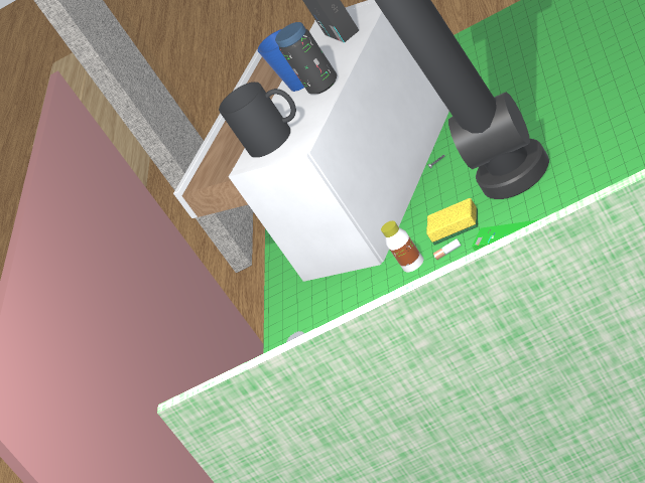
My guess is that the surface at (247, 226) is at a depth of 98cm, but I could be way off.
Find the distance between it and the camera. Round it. ~483cm.
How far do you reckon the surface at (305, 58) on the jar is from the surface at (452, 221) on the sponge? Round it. ~40cm.
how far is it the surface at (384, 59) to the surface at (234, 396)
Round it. ~94cm.
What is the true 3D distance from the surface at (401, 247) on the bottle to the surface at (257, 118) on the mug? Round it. ~34cm.
